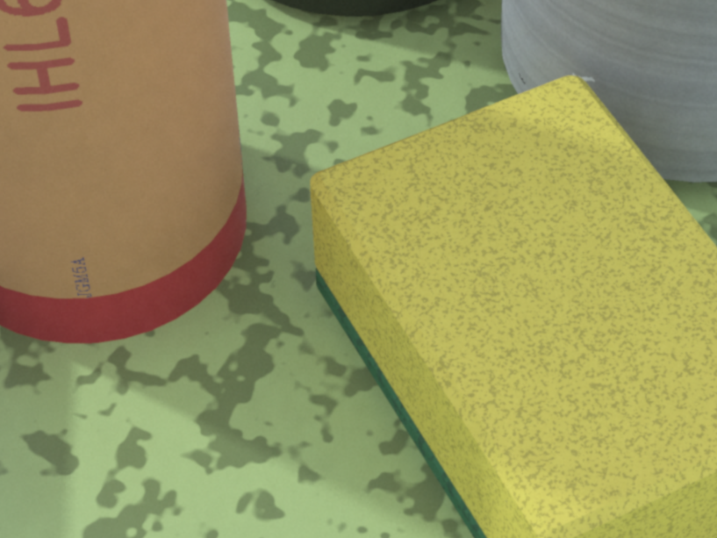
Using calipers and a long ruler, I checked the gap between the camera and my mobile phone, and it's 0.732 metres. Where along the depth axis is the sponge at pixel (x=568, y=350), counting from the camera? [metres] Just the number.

0.367

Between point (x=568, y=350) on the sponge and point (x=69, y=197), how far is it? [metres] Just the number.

0.096

